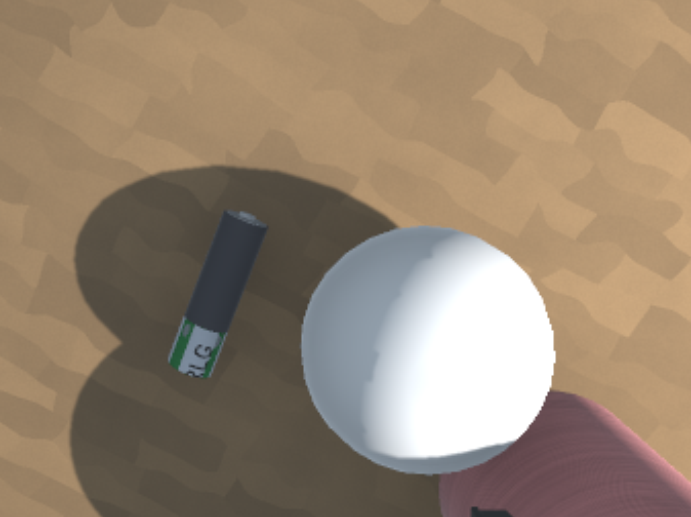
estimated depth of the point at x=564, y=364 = 276 millimeters
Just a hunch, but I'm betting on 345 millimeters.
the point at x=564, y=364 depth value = 276 millimeters
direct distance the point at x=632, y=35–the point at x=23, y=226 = 190 millimeters
